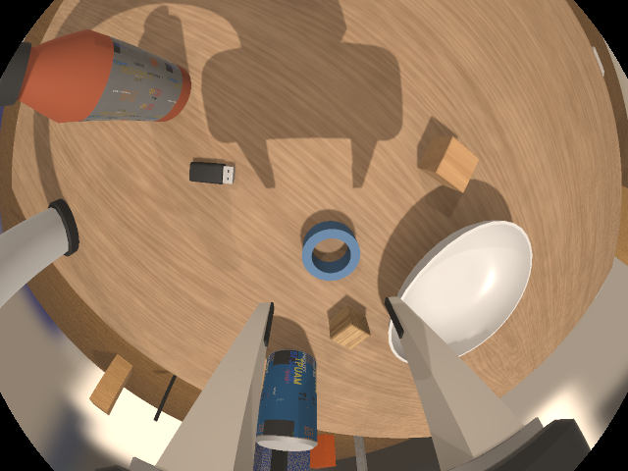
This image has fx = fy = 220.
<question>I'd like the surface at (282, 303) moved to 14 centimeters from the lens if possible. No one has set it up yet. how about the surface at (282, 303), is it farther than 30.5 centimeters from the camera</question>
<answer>No.</answer>
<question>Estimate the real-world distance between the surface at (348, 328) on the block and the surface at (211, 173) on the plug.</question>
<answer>Around 18.5 centimeters.</answer>
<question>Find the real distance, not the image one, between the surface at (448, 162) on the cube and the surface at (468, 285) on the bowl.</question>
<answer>Around 16.2 centimeters.</answer>
